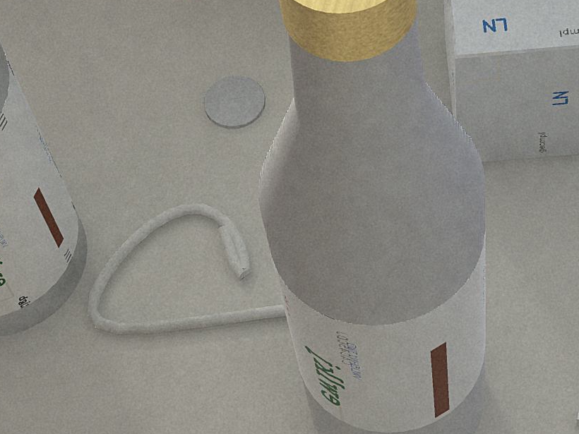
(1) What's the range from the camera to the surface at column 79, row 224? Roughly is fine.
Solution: ~0.55 metres.
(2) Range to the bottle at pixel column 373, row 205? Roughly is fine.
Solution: ~0.37 metres.
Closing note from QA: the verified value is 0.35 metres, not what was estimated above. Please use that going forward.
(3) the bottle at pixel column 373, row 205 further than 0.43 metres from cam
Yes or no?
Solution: No.
